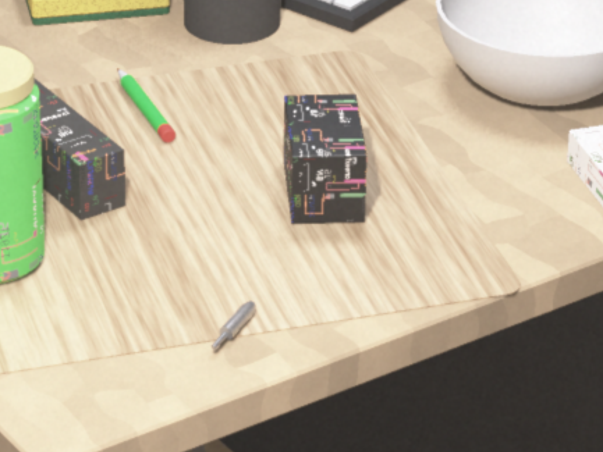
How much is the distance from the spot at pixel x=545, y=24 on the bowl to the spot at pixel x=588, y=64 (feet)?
around 0.5 feet

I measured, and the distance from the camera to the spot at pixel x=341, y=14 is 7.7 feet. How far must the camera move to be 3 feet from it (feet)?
4.7 feet

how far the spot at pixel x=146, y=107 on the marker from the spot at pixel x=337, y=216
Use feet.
around 0.7 feet

